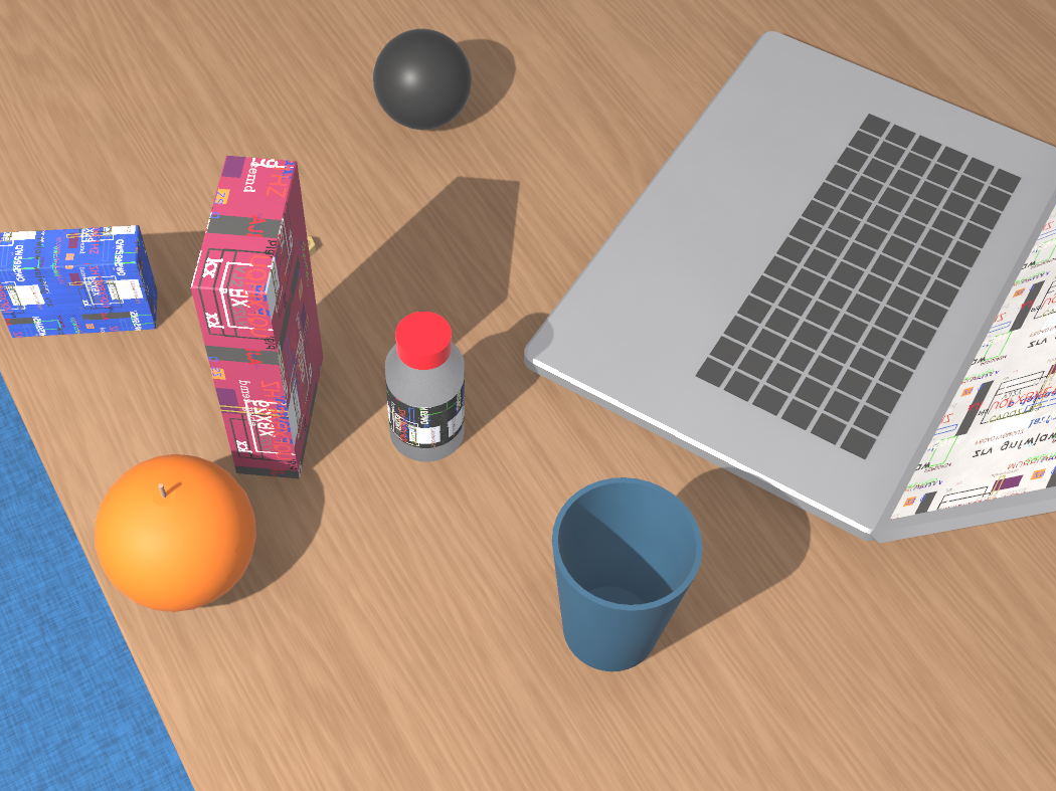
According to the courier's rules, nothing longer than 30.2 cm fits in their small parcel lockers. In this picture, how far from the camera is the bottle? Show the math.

True size ≈ 4.2 cm
Edges: (386, 386), (464, 386)
Apparent size = 464 - 386 = 78 px
Focal length ≈ 1440 px
Distance = focal length · true size / apparent size = 1440 · 4.2 / 78 = 77.5 cm
